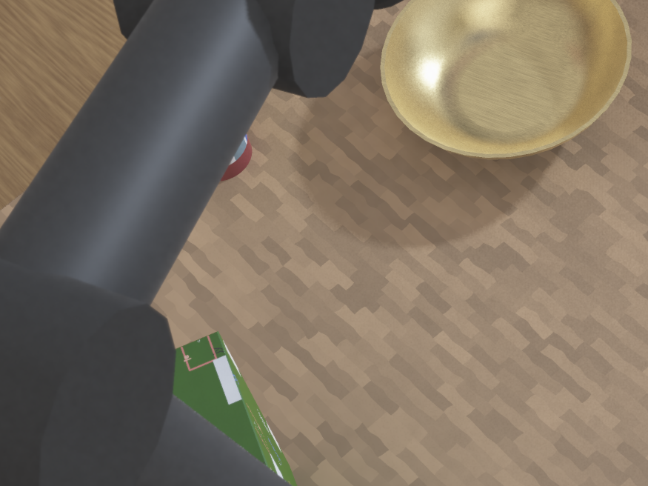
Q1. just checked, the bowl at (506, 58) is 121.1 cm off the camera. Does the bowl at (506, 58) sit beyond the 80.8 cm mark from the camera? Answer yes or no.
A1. Yes.

